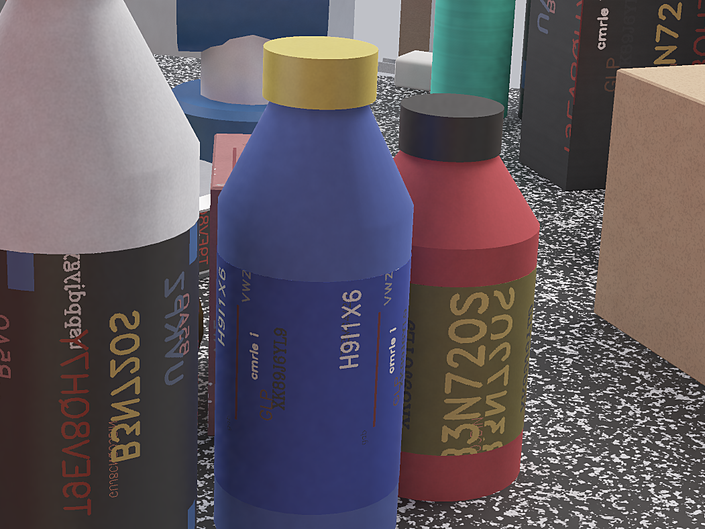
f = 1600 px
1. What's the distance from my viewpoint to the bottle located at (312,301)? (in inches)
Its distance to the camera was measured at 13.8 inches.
13.8
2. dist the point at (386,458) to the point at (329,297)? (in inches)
1.8
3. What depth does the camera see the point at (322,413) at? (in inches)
14.2
